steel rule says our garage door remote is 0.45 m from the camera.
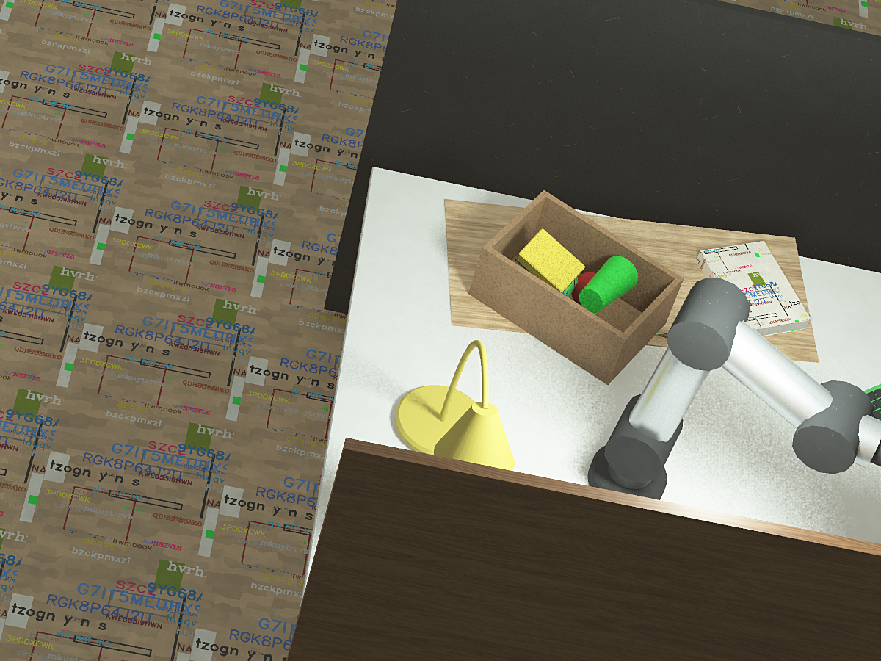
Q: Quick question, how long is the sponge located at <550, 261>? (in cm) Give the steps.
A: Depth ≈ 409.6 cm
Edge pixels: (527, 243), (571, 282)
Size in pixels = sqrt((571 - 527)^2 + (282 - 243)^2) = 59 px
Focal length ≈ 2360 px
Real size = depth * size in pixels / focal length = 409.6 * 59 / 2360 = 10.2 cm
